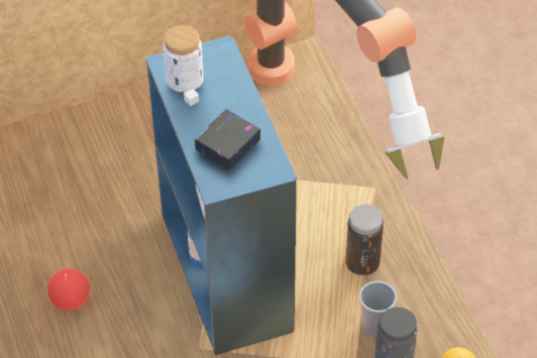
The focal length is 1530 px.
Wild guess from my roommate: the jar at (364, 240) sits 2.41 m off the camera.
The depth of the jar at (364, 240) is 2.79 m.
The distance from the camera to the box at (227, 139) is 2.46 m.
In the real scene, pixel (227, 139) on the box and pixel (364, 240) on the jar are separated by 0.43 m, point to point.
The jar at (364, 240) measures 0.06 m across.
